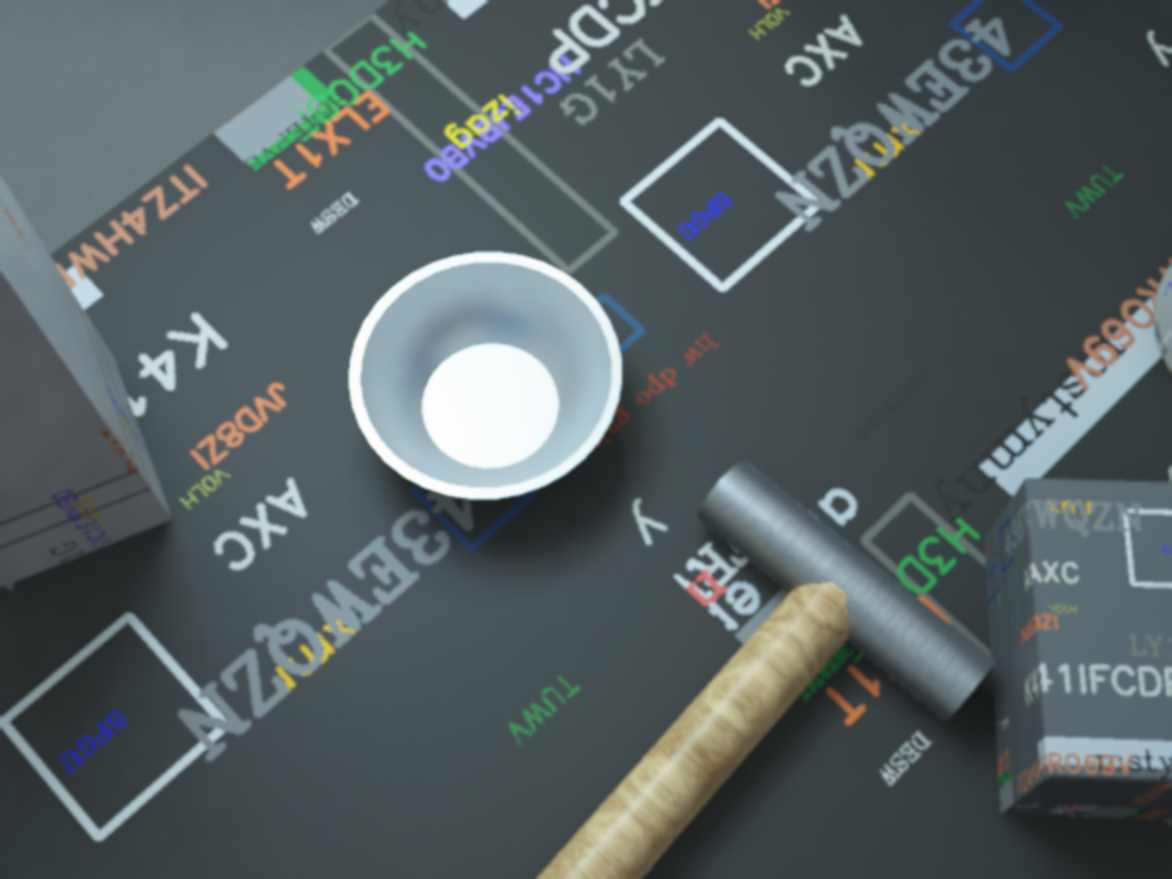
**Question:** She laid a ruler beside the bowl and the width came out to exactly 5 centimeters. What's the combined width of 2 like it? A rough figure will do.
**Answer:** 10 centimeters

